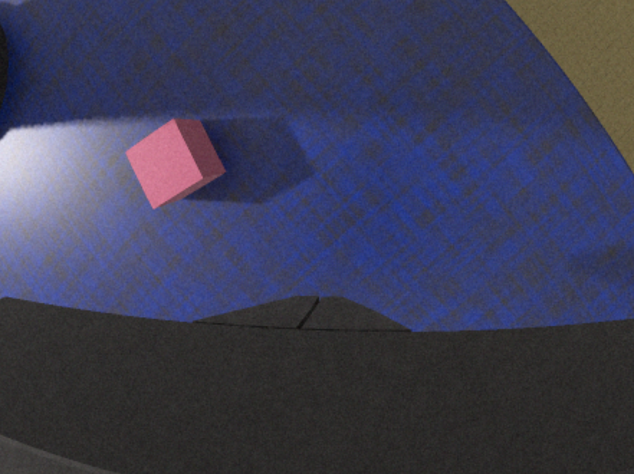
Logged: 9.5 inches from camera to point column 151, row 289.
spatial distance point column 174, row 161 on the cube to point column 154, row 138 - 0.6 inches.
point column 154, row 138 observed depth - 7.4 inches.
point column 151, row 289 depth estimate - 9.5 inches.
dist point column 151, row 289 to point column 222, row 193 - 2.9 inches.
